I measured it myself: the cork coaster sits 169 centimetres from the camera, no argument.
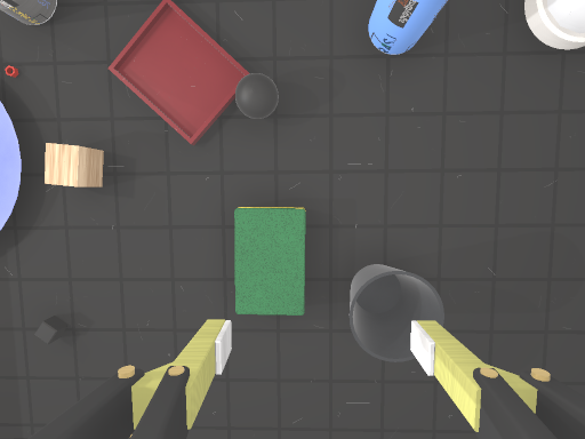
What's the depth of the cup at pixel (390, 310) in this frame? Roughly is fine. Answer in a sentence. The cup at pixel (390, 310) is at a depth of 36 centimetres.
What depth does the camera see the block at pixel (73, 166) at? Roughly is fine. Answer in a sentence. Relative to the camera, the block at pixel (73, 166) sits at a depth of 32 centimetres.
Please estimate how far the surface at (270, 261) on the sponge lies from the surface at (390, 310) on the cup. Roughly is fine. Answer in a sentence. The distance from the surface at (270, 261) on the sponge to the surface at (390, 310) on the cup is 14 centimetres.
